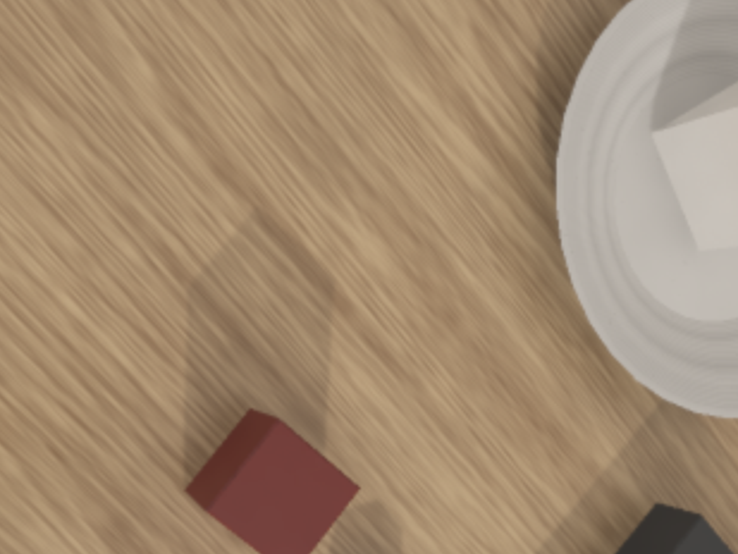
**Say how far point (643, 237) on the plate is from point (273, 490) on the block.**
18.4 centimeters.

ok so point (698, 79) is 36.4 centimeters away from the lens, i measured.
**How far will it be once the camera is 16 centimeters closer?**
20.4 centimeters.

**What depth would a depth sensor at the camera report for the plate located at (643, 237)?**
35.1 centimeters.

